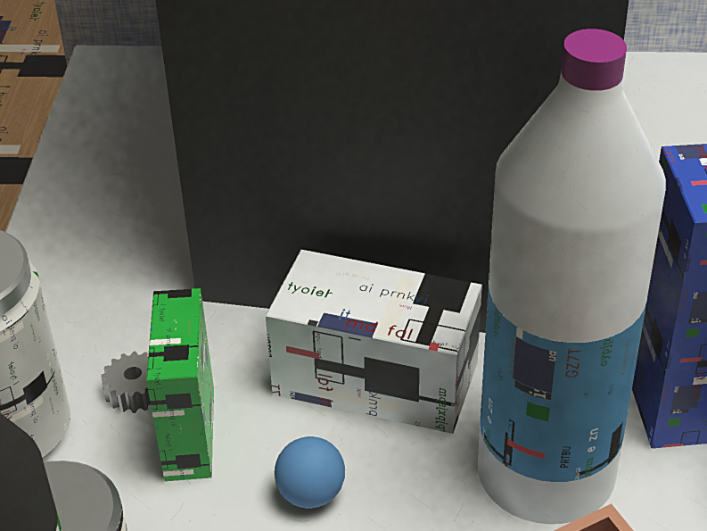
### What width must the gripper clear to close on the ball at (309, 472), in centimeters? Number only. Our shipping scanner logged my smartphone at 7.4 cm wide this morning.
4.1

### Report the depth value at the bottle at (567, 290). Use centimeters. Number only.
66.3

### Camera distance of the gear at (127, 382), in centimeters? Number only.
84.5

